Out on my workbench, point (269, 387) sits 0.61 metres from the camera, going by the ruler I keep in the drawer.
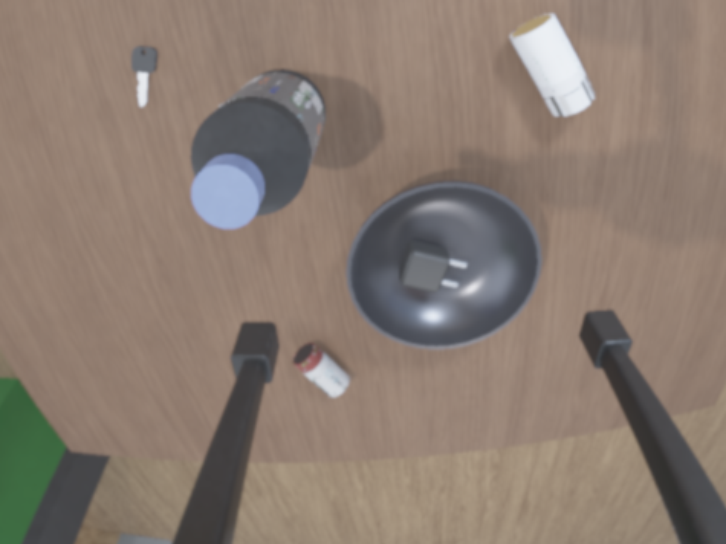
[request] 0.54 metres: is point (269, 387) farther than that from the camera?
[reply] Yep
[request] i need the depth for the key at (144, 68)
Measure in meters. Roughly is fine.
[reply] 0.39
